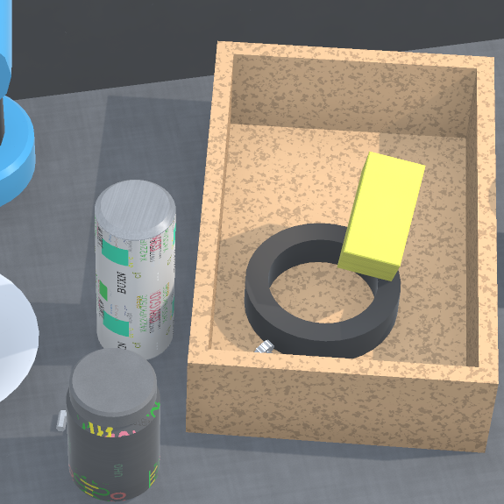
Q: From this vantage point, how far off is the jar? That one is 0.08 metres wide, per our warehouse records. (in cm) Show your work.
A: True size = 8.0 cm (your figure)
Edges: (67, 424), (159, 424)
Apparent size = 159 − 67 = 92 px
Focal length ≈ 2320 px
Depth = focal length × true size / apparent size = 2320 × 8.0 / 92 = 201.7 cm
